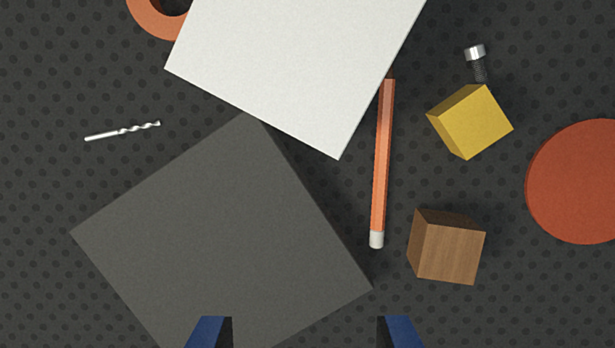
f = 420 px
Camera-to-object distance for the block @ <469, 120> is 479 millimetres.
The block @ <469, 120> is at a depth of 479 millimetres.
